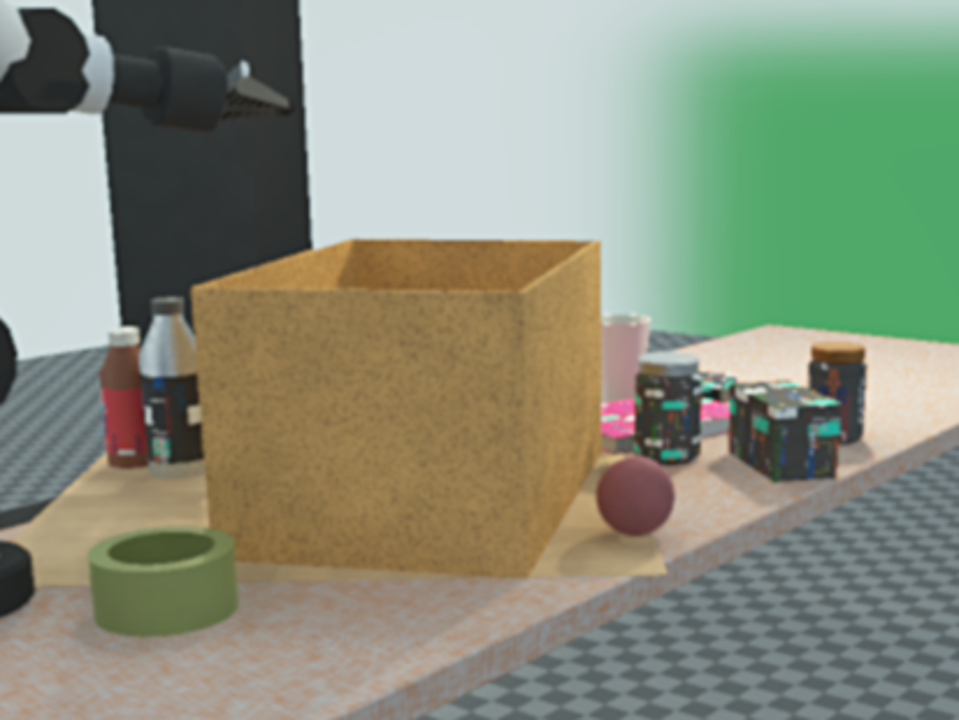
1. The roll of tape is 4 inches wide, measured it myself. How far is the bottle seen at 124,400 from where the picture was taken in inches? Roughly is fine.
56
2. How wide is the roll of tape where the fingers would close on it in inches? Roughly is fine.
4
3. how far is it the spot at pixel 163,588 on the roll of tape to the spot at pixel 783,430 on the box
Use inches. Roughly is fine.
25
